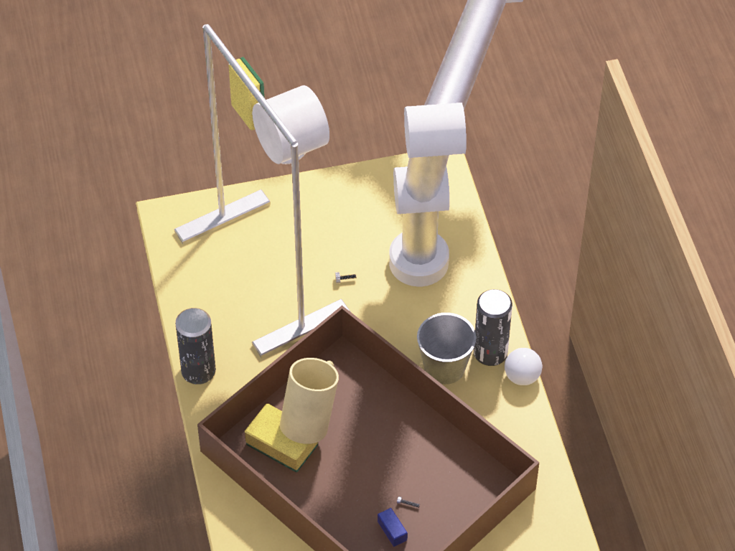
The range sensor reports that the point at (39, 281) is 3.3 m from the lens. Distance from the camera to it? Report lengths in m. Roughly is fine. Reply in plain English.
No need to estimate: it's 3.3 m.
